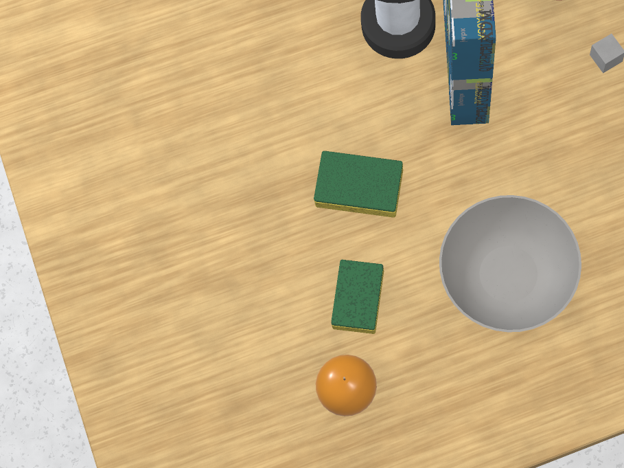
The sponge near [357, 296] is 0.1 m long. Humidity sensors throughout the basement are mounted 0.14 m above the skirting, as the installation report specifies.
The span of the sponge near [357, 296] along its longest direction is 0.1 m.
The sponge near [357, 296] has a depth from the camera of 2.2 m.
